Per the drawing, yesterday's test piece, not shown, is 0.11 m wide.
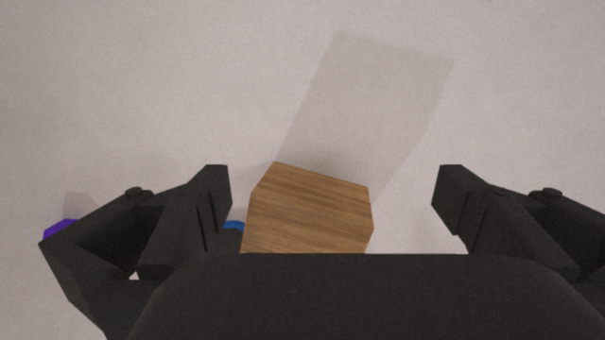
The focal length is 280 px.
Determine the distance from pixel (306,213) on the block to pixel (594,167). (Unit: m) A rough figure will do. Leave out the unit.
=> 0.16
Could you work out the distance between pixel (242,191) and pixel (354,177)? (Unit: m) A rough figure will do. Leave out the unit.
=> 0.08
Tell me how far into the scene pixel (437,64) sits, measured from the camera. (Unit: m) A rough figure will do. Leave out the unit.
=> 0.15
